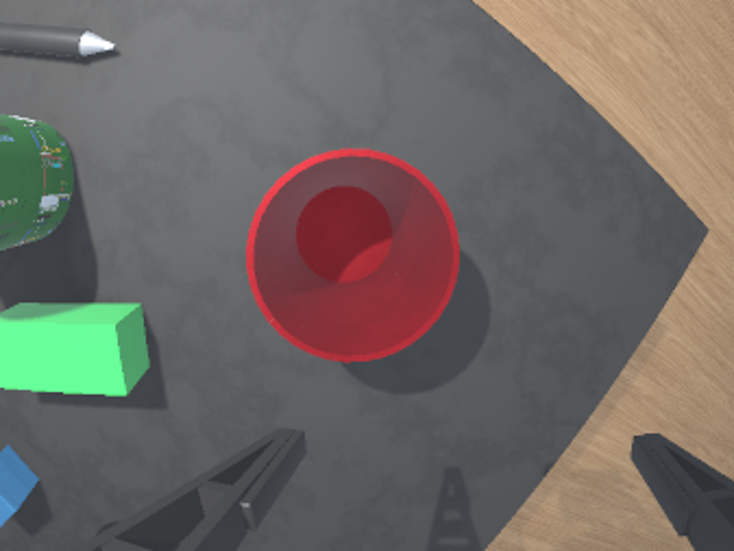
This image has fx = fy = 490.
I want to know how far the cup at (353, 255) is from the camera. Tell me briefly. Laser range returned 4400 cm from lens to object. About 28.7 cm, going by the photo. Is 4400 cm a typo?
